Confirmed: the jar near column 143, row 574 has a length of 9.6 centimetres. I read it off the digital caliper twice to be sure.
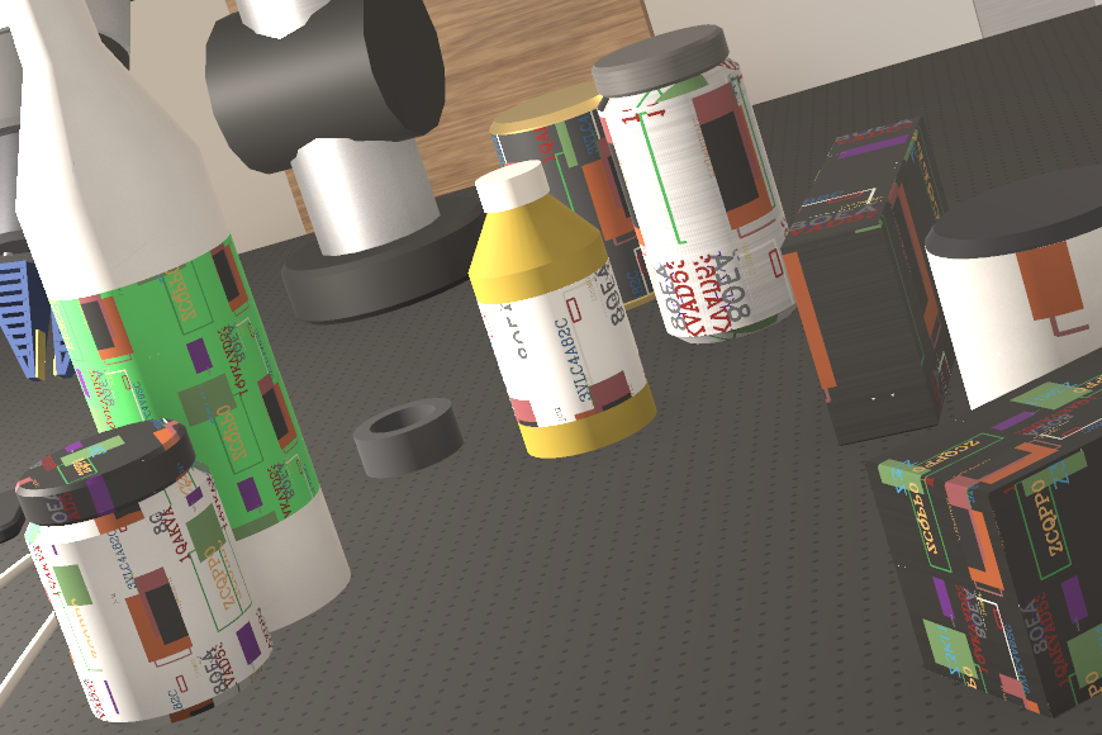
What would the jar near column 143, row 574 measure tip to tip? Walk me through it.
Actual size = 9.6 cm, as given
So the length is 9.6 cm.
